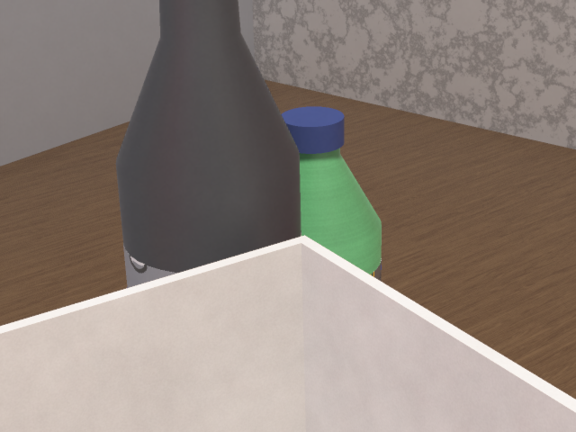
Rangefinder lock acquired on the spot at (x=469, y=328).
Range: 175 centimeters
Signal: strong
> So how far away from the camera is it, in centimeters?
175 centimeters
